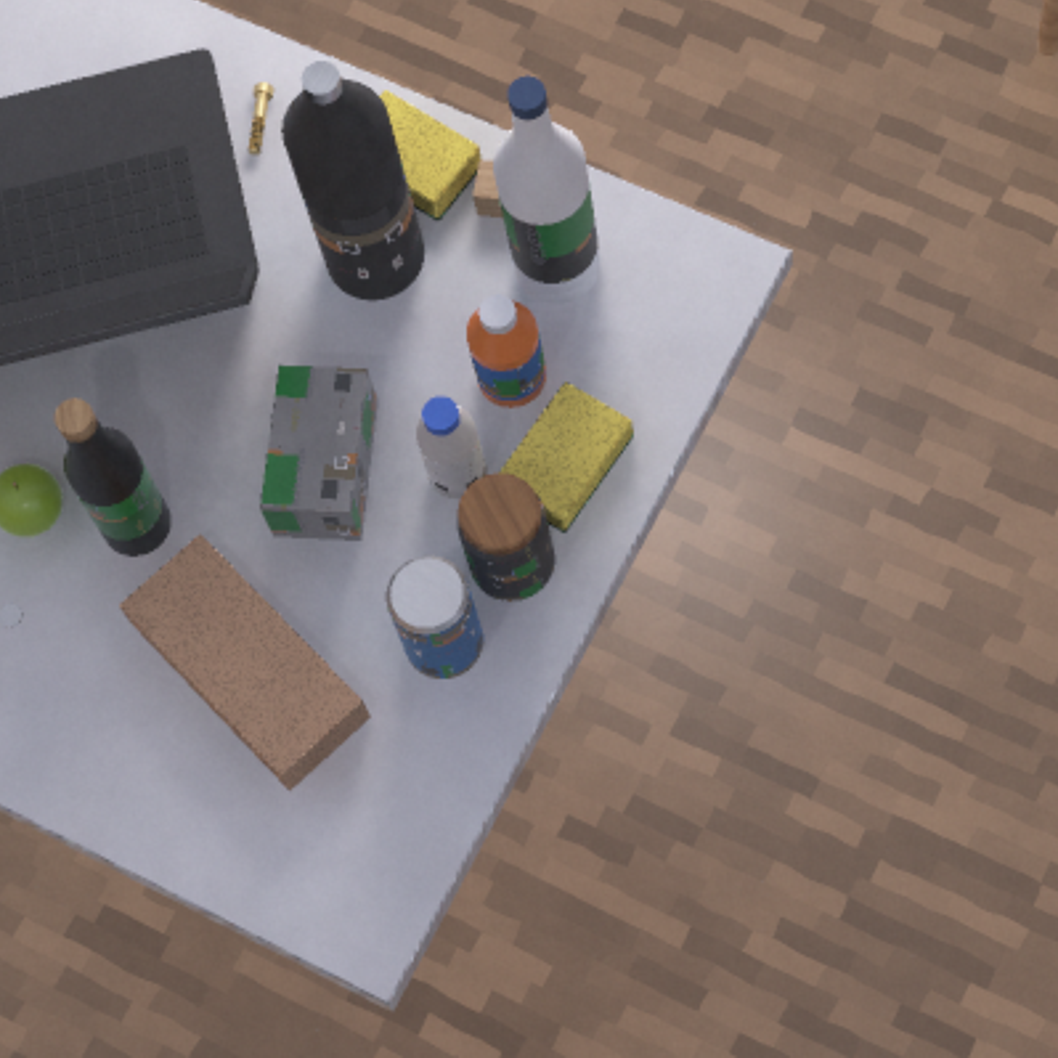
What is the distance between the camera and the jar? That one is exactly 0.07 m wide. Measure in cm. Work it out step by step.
Actual size = 7.0 cm (your figure)
Edge pixels: (465, 547), (547, 526)
Size in the image = √((547 - 465)² + (547 - 526)²) = 85 px
Focal length ≈ 2900 px
Depth = focal length · actual size / size in the image = 2900 · 7.0 / 85 = 238.8 cm
